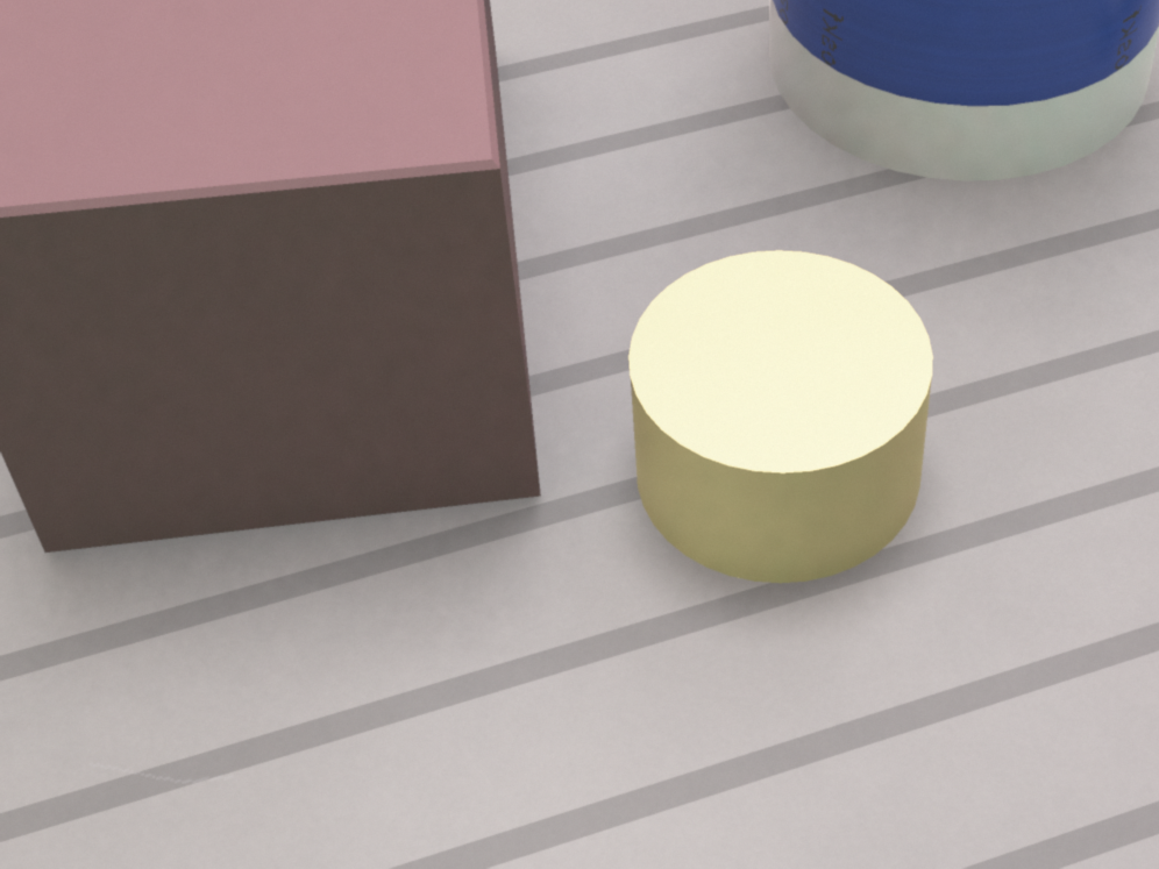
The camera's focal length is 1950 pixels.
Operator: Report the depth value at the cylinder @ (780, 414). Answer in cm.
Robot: 24.2
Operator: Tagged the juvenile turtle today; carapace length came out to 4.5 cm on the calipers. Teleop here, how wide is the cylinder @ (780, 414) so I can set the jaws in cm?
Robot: 3.7
